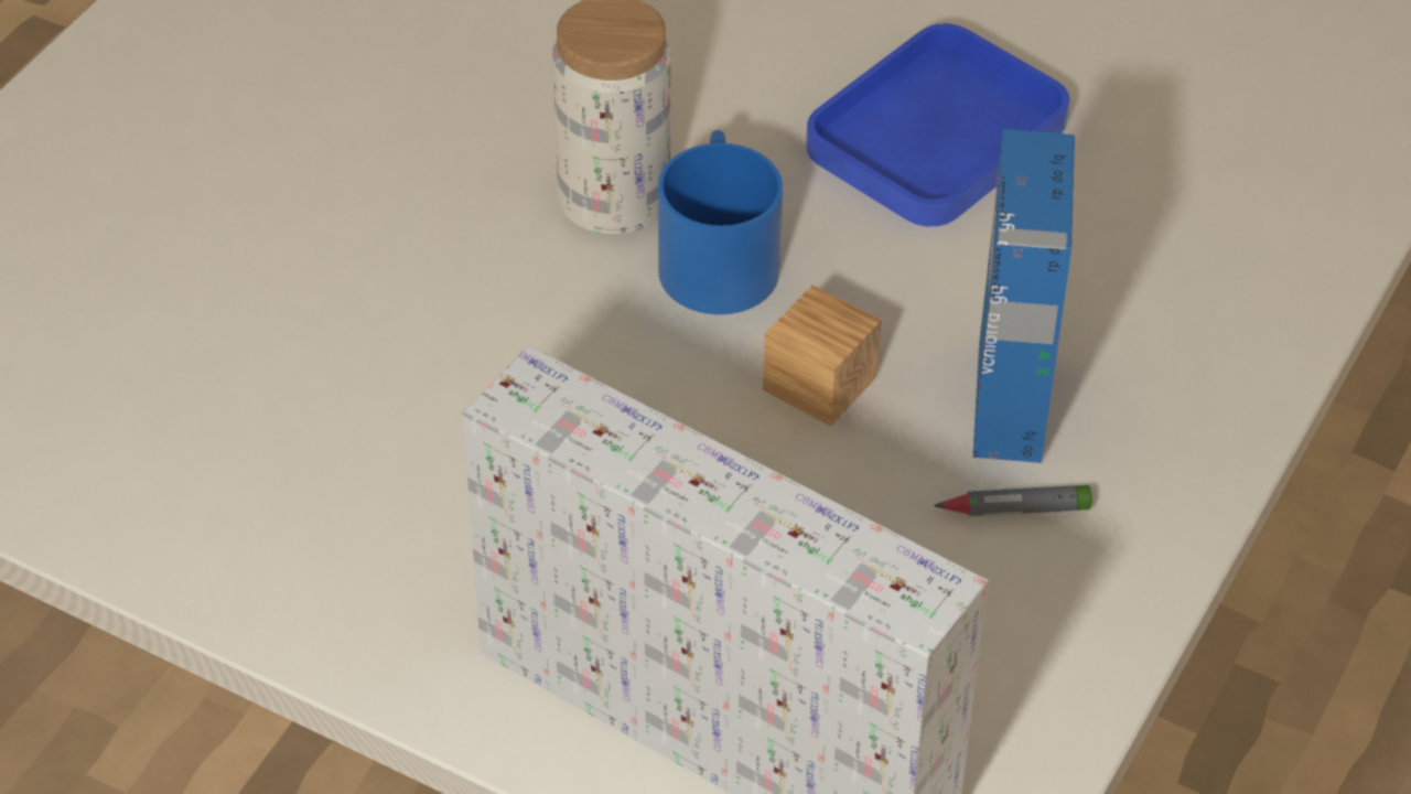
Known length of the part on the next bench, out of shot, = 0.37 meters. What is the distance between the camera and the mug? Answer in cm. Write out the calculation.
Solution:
Actual size ≈ 12.0 cm
Edge pixels: (720, 130), (720, 314)
Apparent size = 314 - 130 = 184 px
Focal length ≈ 2990 px
Distance from the camera = focal length * actual size / apparent size = 2990 * 12.0 / 184 = 195.0 cm
